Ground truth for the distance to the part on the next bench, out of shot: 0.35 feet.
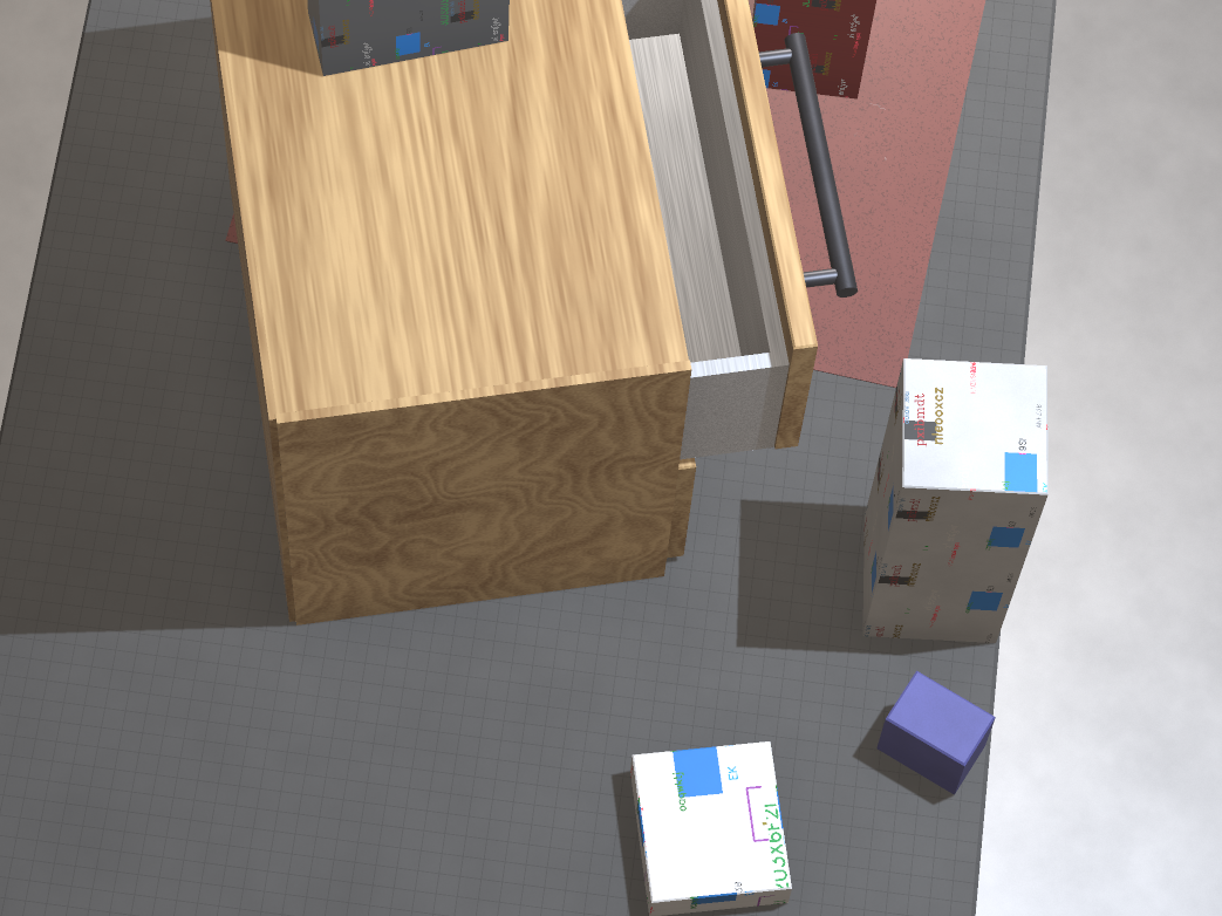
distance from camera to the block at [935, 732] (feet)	6.6
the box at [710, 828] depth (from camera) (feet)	6.6
